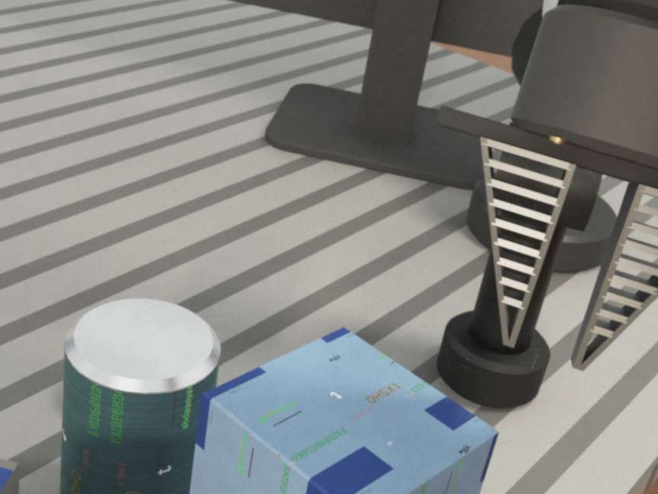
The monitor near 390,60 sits 947 millimeters from the camera.
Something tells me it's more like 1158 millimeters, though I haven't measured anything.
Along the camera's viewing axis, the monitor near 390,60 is 947 millimeters out.
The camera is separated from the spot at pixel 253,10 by 1320 millimeters.
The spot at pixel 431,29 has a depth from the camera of 927 millimeters.
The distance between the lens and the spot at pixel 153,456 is 469 millimeters.
